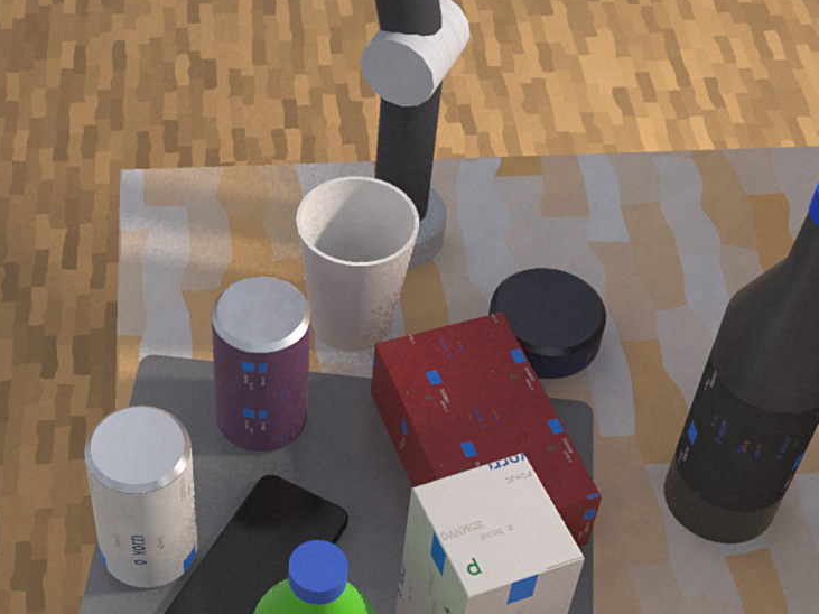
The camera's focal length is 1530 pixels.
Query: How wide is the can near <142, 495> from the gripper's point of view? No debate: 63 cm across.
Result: It looks closer to 63 millimetres, so I'd double-check that 63 cm.
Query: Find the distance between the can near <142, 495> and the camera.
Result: 927 millimetres
